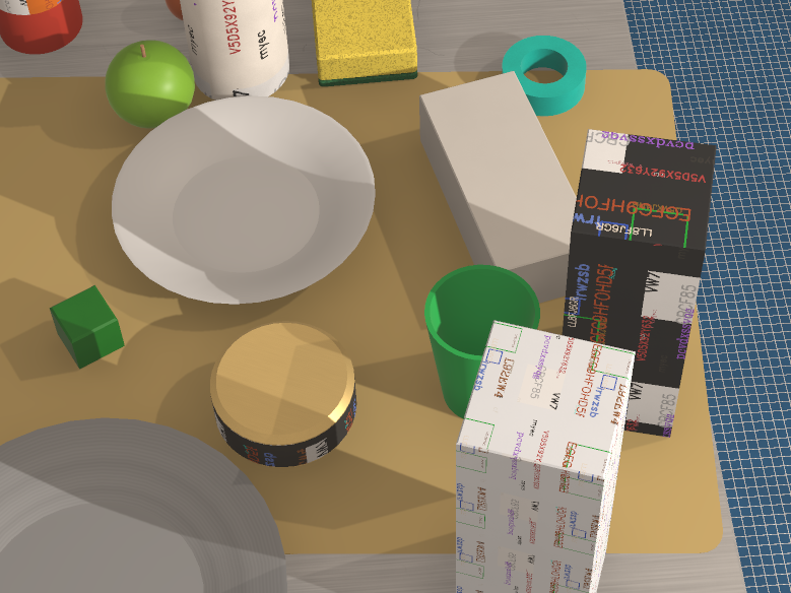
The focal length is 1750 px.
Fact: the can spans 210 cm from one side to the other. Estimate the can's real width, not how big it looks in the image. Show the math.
210 cm can't be right, so I'll go by the picture.
Distance from the camera: about 101.7 cm
Edge pixels: (212, 401), (354, 387)
Span in the image = sqrt((354 - 212)^2 + (401 - 387)^2) = 143 px
Physical span = distance from the camera * span in the image / focal length = 101.7 * 143 / 1750 = 8.3 cm
